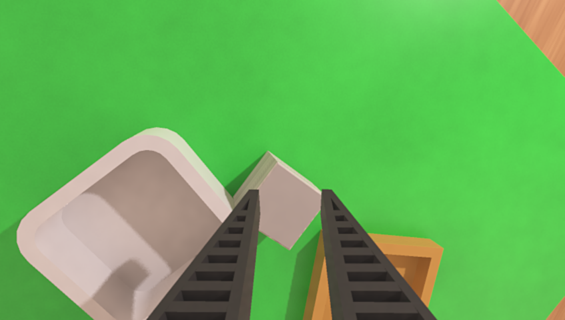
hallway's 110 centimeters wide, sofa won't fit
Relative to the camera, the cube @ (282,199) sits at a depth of 18 centimeters.
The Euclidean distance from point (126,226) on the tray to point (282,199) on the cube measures 9.5 centimeters.
